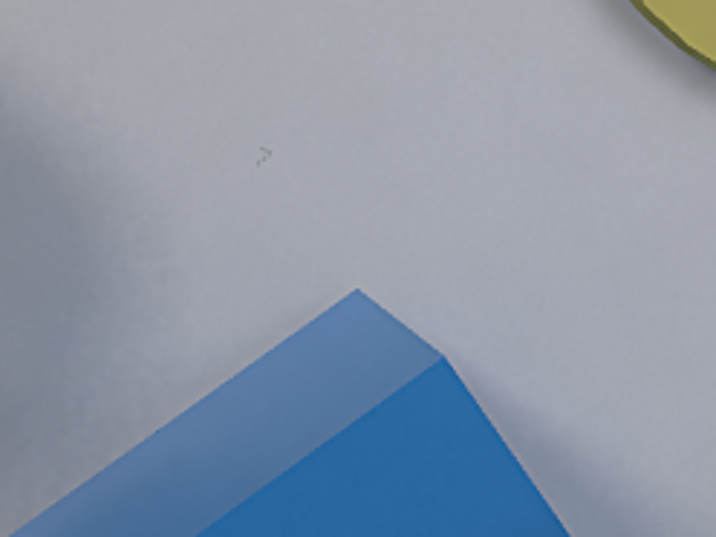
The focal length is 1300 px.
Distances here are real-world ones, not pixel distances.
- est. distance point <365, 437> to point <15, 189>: 7.8 centimetres
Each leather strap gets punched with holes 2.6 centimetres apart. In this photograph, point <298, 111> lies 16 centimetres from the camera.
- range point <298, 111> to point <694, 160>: 5.1 centimetres
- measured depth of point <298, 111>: 16 centimetres
